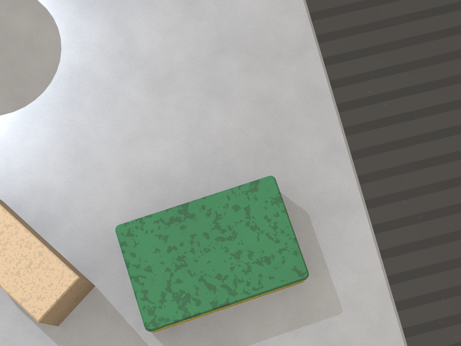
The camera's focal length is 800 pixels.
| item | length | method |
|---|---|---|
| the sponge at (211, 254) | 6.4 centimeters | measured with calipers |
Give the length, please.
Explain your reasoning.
Physical size = 6.4 cm (as stated)
So the length is 6.4 cm.
